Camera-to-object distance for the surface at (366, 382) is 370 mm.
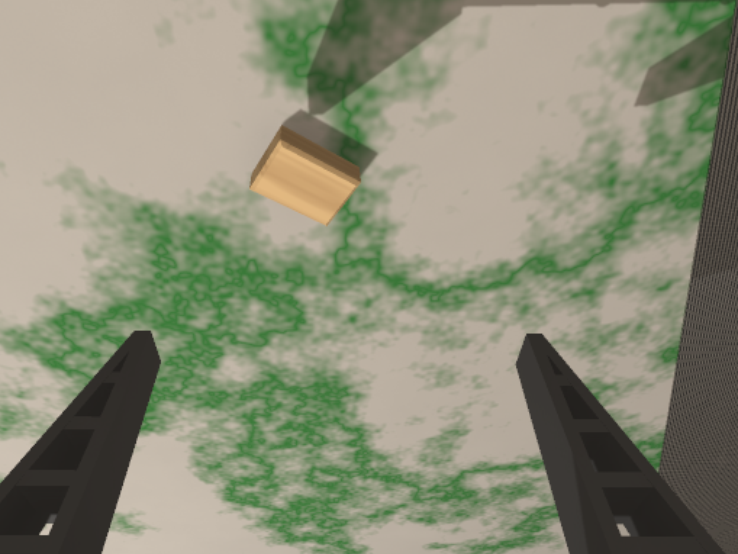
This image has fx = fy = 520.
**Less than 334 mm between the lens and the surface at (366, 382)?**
No

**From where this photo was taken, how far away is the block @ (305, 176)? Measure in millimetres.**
Approximately 230 mm

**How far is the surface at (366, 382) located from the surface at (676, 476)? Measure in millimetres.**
Approximately 3088 mm

